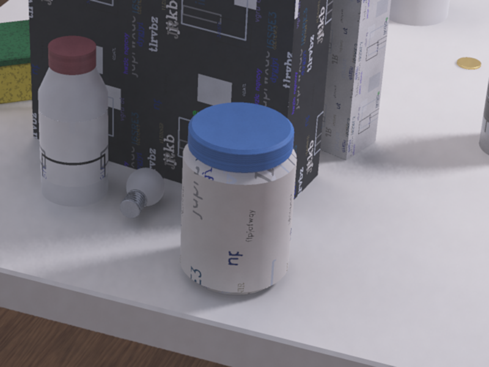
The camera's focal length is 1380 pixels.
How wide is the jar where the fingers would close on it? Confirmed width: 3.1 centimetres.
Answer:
3.1 centimetres.
